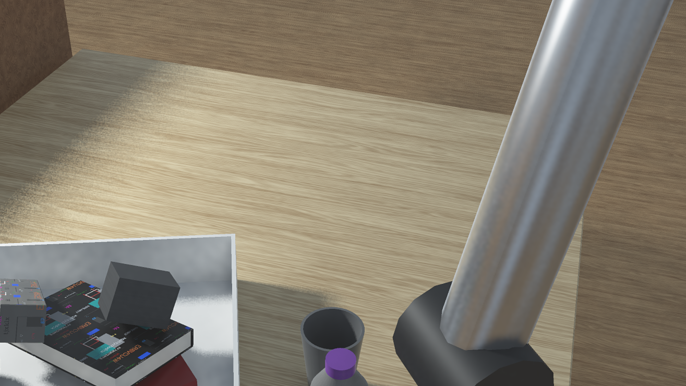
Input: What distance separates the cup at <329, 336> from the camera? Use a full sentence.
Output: The camera is separated from the cup at <329, 336> by 97.8 cm.
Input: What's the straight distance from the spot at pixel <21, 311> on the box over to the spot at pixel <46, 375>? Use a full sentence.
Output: The segment joining the spot at pixel <21, 311> on the box and the spot at pixel <46, 375> has a length of 16.1 cm.
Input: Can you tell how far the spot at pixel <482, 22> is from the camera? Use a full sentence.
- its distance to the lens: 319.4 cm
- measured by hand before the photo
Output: The spot at pixel <482, 22> has a depth from the camera of 319.4 cm.
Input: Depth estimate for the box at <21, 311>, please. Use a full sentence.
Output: In camera coordinates, the box at <21, 311> has a depth of 79.6 cm.
